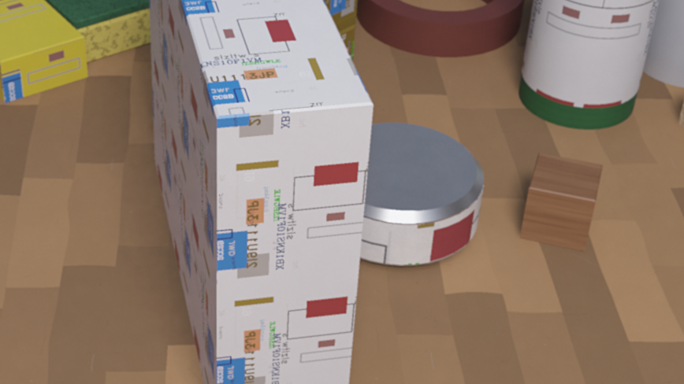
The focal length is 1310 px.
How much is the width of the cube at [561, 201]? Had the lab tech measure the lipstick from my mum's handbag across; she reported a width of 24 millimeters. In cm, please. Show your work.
Distance from the camera ≈ 64.7 cm
Edge pixels: (528, 195), (594, 208)
Apparent size = √((594 − 528)² + (208 − 195)²) = 67 px
Actual size = distance from the camera × apparent size ÷ focal length = 64.7 × 67 ÷ 1310 = 3.3 cm
